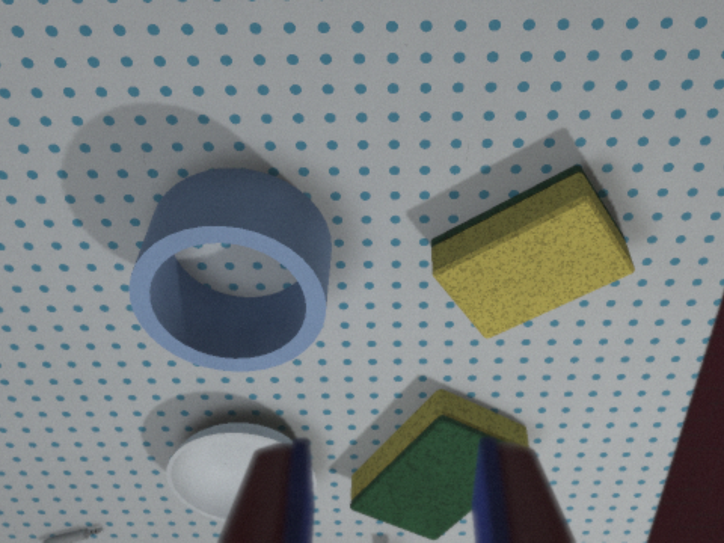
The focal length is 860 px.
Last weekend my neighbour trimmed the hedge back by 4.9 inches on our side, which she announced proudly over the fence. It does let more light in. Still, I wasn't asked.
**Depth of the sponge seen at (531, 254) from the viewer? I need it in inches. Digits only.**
16.5

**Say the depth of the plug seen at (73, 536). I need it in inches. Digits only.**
24.8

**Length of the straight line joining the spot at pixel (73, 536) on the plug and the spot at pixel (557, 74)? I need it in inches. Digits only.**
18.7

